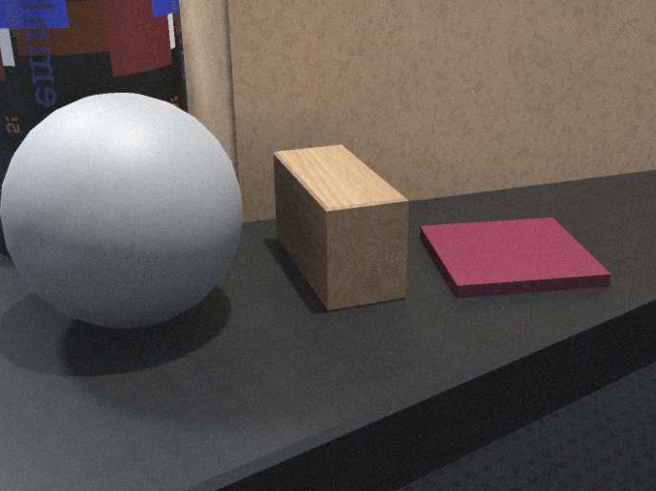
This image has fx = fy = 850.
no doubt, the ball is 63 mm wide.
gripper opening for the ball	63 mm
